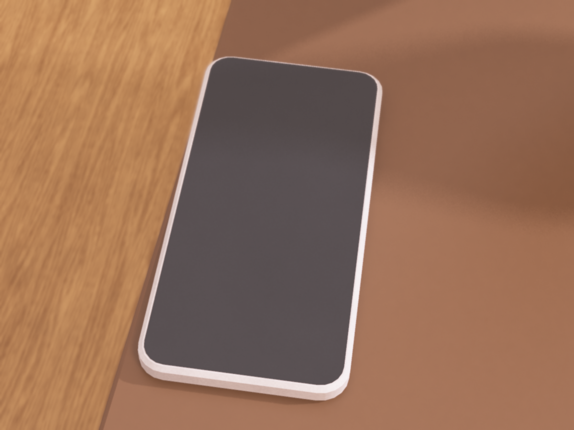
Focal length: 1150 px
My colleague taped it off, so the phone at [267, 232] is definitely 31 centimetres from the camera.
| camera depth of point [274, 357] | 28.7 centimetres. |
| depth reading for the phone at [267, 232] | 31 centimetres. |
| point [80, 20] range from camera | 137.4 centimetres. |
